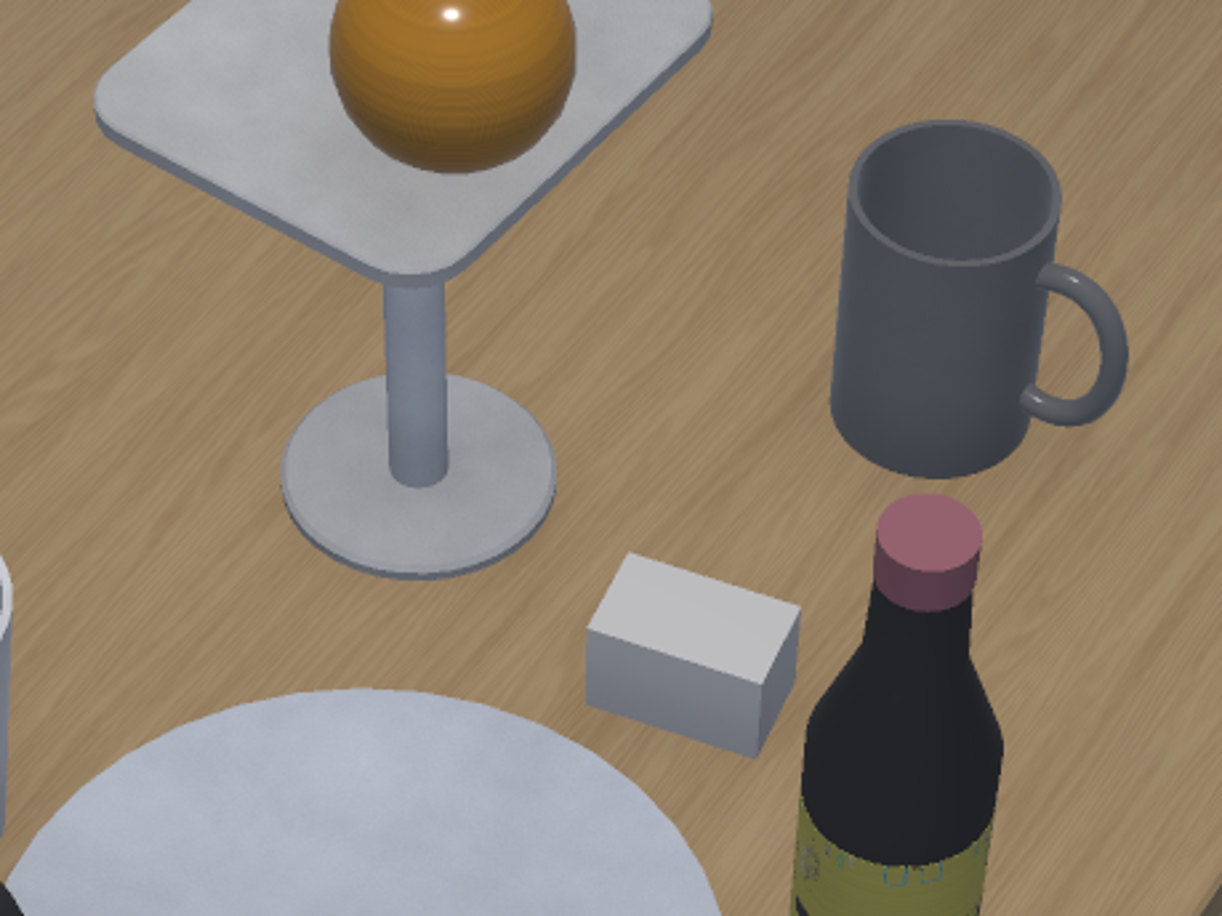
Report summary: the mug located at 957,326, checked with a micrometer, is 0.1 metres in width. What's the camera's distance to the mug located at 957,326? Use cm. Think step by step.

Real size ~ 10.0 cm (from the question)
Edges: (839, 299), (1108, 299)
Apparent size = 1108 - 839 = 269 px
Focal length ~ 4060 px
Depth = focal length * real size / apparent size = 4060 * 10.0 / 269 = 150.9 cm
